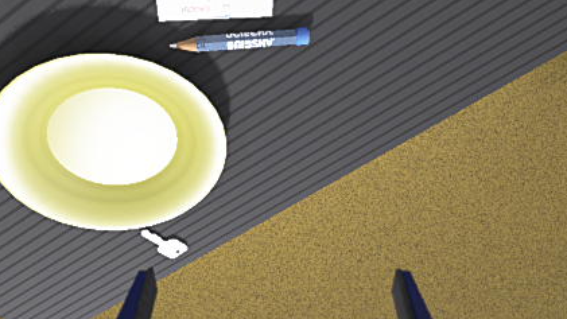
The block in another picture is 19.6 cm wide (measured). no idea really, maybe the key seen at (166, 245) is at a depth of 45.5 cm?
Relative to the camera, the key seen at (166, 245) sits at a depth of 42.2 cm.
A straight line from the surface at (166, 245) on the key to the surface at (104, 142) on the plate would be 12.4 cm long.
